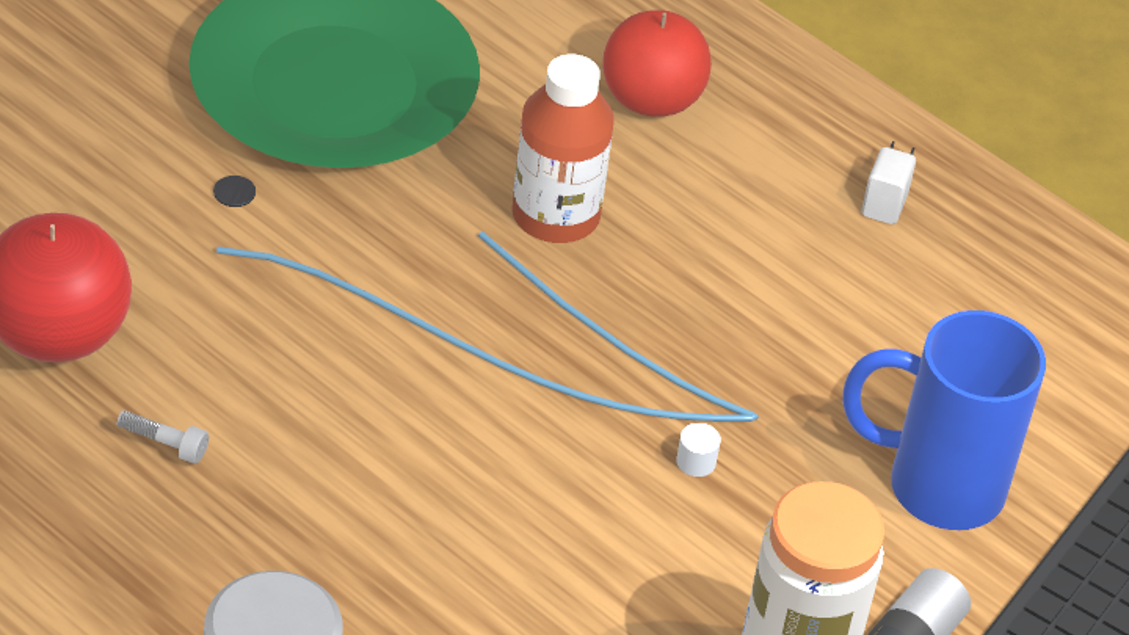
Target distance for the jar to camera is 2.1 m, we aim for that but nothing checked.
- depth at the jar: 1.6 m
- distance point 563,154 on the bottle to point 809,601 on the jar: 0.4 m
